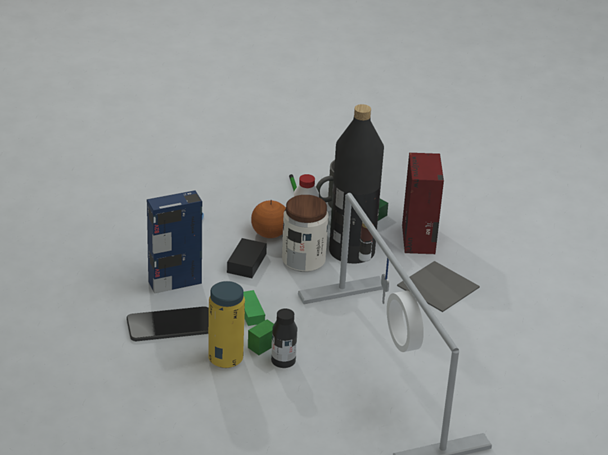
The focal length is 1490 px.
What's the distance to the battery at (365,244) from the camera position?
Relative to the camera, the battery at (365,244) sits at a depth of 2.56m.
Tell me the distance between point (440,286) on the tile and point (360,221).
As the crow flies, point (440,286) on the tile to point (360,221) is 0.19m.
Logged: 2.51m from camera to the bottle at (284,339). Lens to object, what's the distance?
Seen from the camera, the bottle at (284,339) lies at a depth of 2.51m.
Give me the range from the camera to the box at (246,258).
The depth of the box at (246,258) is 2.76m.
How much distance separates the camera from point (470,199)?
Point (470,199) is at a depth of 3m.
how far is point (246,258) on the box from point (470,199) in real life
Measured in 3D, the distance from point (246,258) on the box to point (470,199) is 0.52m.
